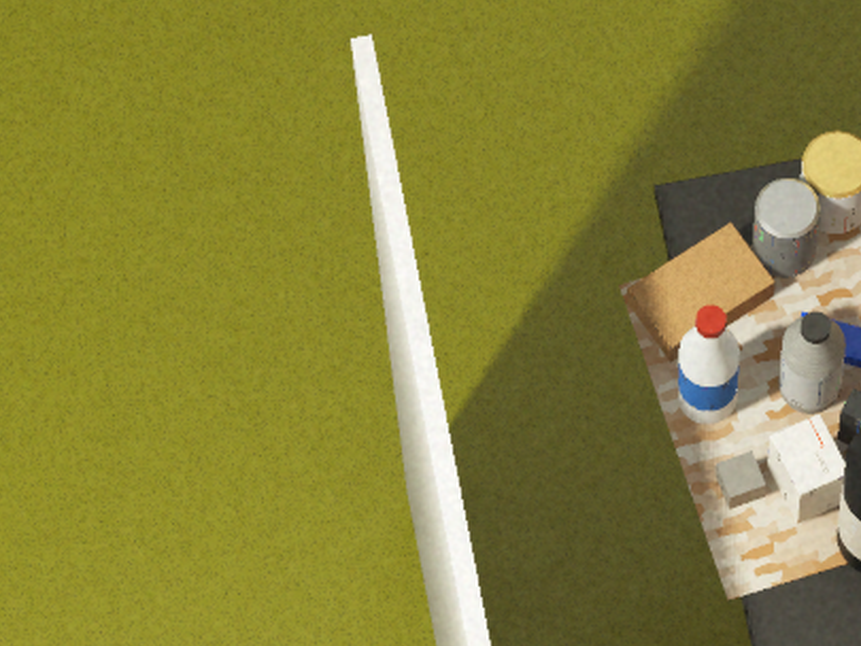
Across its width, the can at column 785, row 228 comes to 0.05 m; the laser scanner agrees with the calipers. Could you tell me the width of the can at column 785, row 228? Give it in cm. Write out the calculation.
Real size ≈ 5.0 cm (your figure)
So the width is 5.0 cm.
